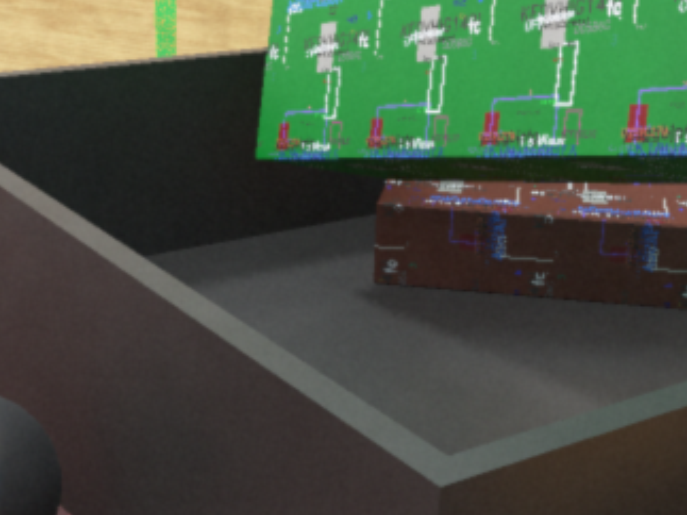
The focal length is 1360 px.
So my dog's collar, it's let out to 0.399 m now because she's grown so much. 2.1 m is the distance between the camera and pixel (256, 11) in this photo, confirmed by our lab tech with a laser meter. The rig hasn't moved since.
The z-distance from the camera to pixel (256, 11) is 2.1 m.
